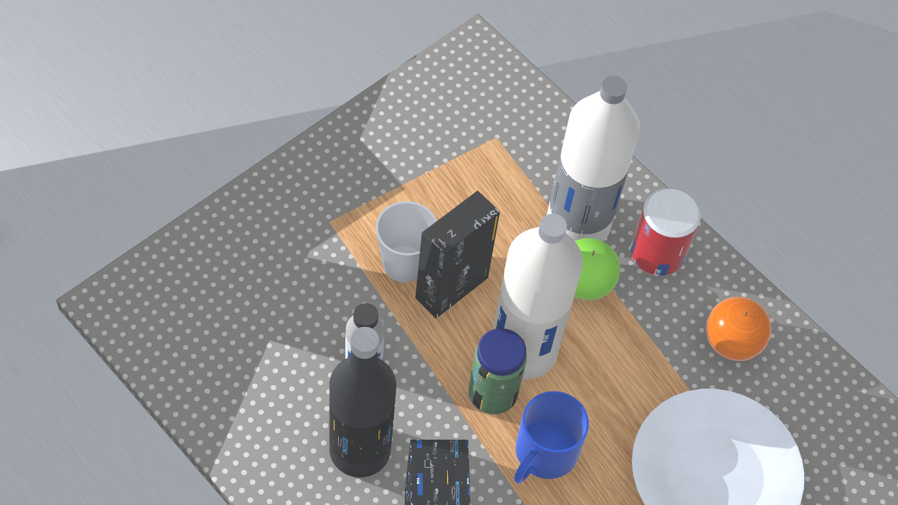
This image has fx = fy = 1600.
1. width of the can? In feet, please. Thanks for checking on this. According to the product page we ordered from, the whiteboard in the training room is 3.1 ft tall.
0.2 ft
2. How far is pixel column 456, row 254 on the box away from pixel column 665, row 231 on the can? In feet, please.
0.9 ft
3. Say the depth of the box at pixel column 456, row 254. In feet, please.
6.4 ft
